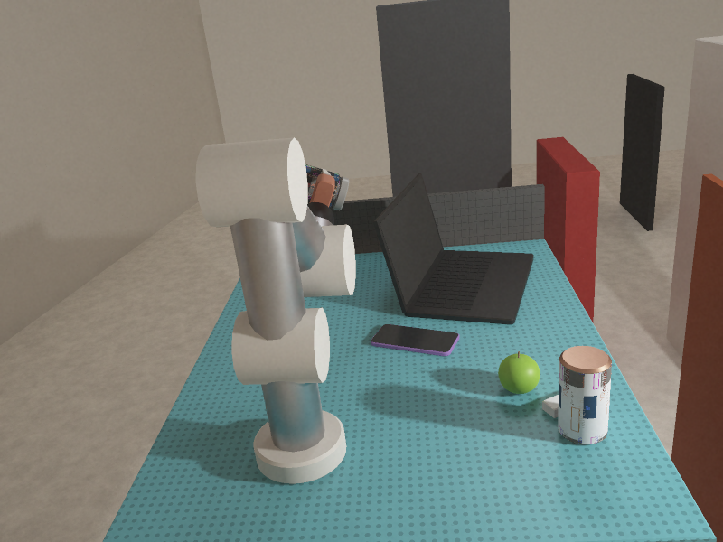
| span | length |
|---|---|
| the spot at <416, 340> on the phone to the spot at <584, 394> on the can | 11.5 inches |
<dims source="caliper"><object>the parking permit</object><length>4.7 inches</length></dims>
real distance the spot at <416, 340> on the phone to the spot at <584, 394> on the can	11.5 inches
